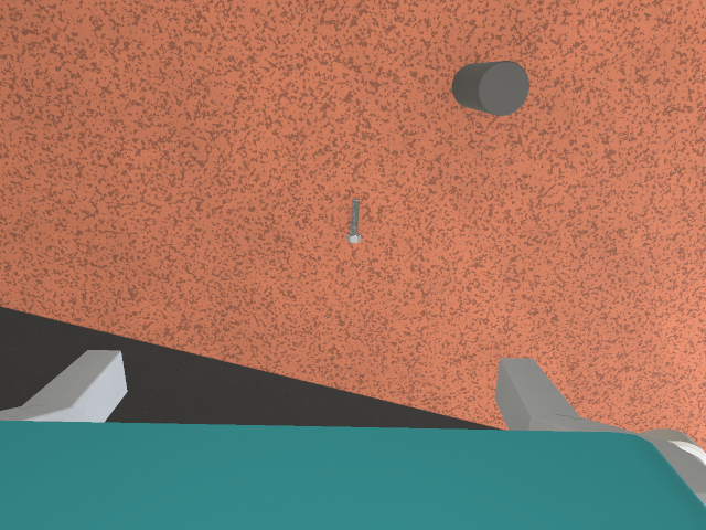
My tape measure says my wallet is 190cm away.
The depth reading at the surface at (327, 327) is 43cm.
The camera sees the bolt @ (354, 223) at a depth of 39cm.
